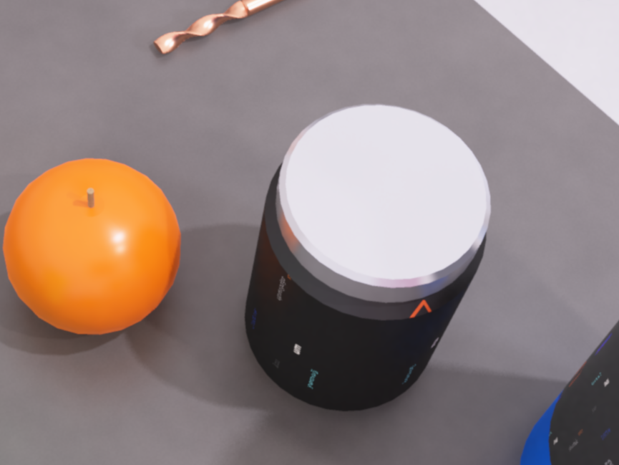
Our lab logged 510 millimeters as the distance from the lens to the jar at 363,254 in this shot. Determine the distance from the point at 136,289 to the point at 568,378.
approximately 233 millimeters
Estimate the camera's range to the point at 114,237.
approximately 569 millimeters
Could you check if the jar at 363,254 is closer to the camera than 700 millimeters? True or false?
true
